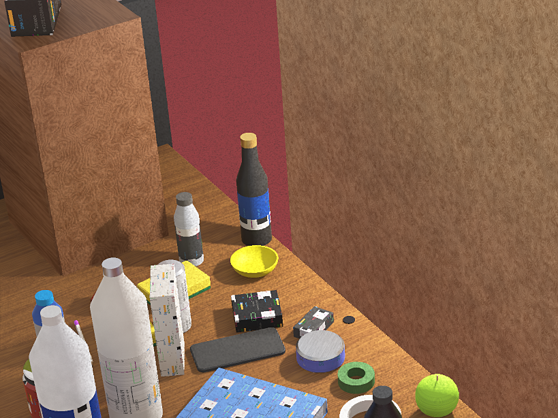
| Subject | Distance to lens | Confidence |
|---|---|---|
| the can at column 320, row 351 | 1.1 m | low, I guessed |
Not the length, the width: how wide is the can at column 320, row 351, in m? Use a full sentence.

Measured across, the can at column 320, row 351 comes to 0.08 m.

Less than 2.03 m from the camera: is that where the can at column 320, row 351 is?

no

